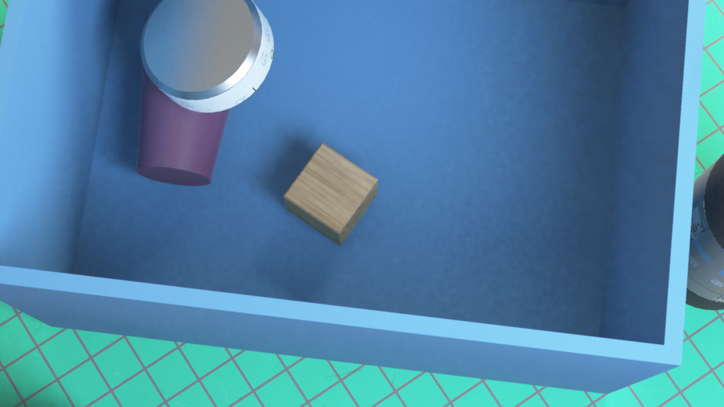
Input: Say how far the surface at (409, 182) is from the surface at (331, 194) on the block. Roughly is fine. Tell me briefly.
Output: Around 0.08 m, point to point.
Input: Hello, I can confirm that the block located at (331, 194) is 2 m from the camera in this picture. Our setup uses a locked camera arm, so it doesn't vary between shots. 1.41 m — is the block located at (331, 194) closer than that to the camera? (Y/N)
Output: N
